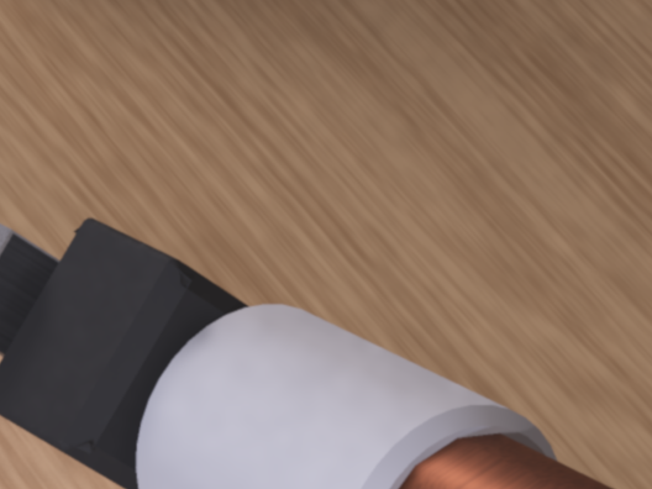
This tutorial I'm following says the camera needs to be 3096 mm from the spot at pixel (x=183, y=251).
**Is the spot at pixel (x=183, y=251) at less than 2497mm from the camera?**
Yes.

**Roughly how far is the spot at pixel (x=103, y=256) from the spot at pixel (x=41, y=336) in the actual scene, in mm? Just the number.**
20

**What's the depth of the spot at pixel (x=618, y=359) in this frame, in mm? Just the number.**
2045

